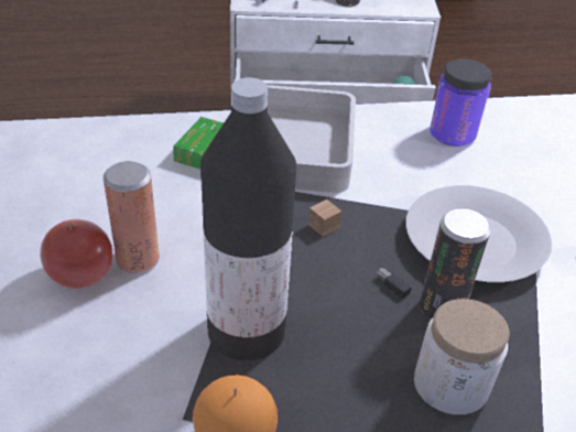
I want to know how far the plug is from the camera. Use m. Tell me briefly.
The camera is separated from the plug by 0.88 m.
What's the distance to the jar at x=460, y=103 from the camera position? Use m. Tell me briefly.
The camera is separated from the jar at x=460, y=103 by 1.051 m.
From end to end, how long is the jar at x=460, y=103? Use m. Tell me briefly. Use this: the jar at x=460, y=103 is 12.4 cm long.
The longest visible dimension of the jar at x=460, y=103 is 0.124 m.
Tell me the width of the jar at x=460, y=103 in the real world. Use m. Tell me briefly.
For the jar at x=460, y=103, the width is 0.071 m.
